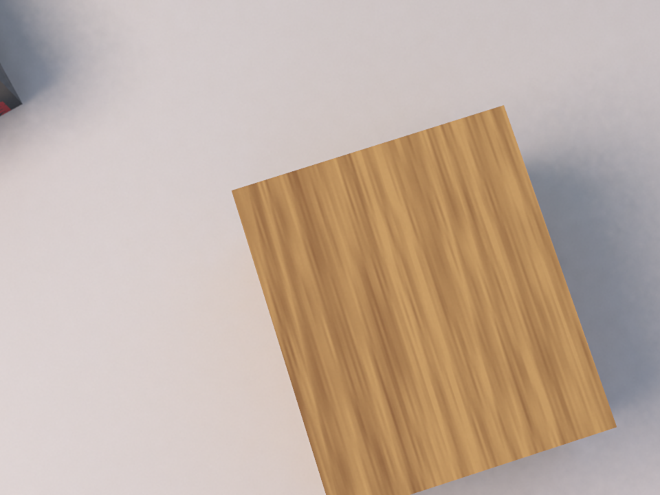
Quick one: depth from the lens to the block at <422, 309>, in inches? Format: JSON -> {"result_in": 8.6}
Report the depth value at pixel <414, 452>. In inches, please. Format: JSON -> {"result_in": 8.4}
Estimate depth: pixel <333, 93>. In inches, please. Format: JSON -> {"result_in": 10.7}
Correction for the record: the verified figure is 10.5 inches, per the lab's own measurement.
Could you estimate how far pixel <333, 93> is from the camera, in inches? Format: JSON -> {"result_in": 10.5}
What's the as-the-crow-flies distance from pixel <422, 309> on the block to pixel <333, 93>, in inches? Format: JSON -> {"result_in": 2.7}
